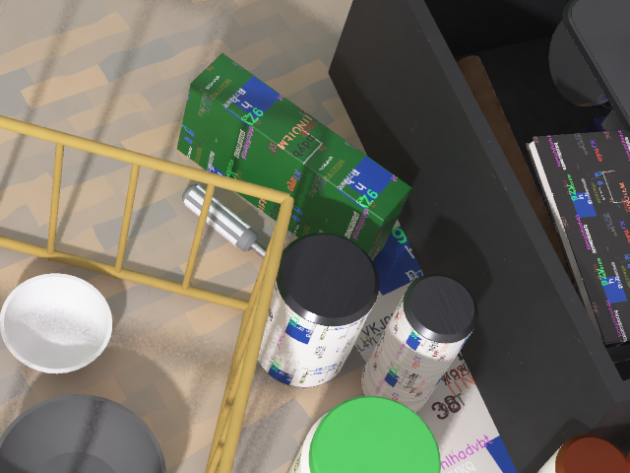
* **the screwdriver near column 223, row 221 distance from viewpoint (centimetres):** 109.9
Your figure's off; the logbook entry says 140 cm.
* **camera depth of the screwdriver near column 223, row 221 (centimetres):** 140
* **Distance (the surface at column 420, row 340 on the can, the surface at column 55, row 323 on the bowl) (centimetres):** 35
